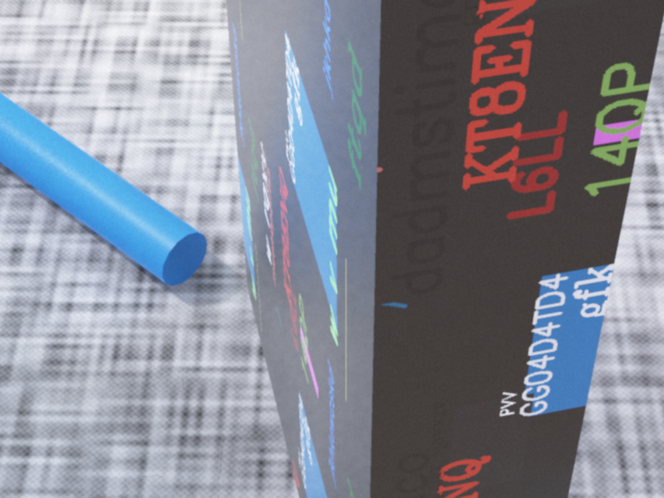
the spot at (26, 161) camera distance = 62 cm
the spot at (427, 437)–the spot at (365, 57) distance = 11 cm
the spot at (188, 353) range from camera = 57 cm
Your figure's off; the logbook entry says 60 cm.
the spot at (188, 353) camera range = 60 cm
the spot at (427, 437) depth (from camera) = 35 cm
